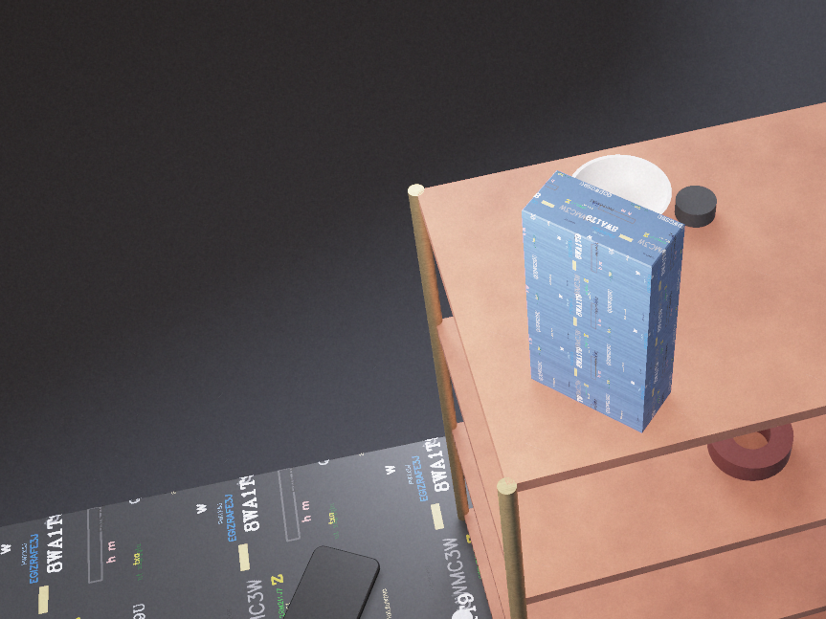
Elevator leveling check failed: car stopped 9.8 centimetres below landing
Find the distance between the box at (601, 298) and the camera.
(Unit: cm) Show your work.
Actual size ≈ 9.9 cm
Edges: (526, 295), (677, 308)
Size in pixels = √((677 − 526)² + (308 − 295)²) = 152 px
Focal length ≈ 1310 px
Depth = focal length × actual size ÷ size in pixels = 1310 × 9.9 ÷ 152 = 85.3 cm
